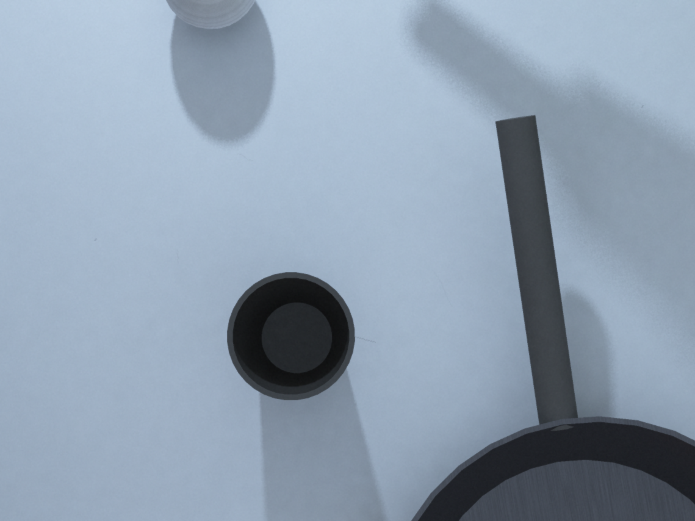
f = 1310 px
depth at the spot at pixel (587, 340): 0.77 metres
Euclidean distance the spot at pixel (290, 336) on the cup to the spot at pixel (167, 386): 0.08 metres
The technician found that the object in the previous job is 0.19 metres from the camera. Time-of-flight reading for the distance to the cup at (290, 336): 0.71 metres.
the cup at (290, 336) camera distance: 0.71 metres
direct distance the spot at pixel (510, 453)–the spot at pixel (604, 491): 0.06 metres
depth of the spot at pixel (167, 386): 0.71 metres
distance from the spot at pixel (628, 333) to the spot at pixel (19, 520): 0.34 metres
